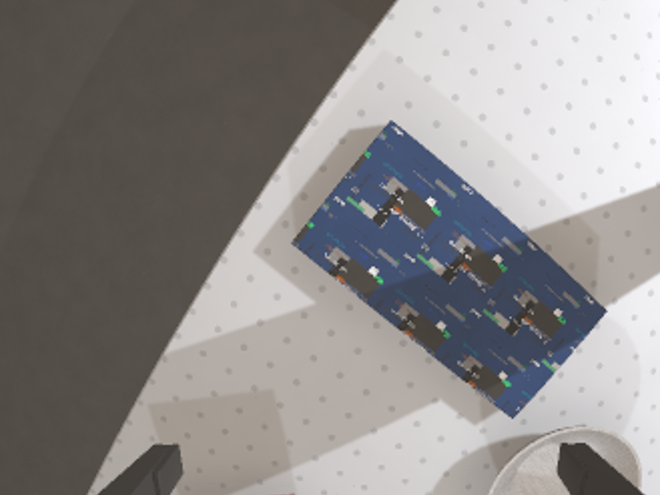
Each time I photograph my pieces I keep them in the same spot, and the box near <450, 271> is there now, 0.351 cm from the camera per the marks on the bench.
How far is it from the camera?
0.351 cm can't be right. It looks like about 0.351 metres.

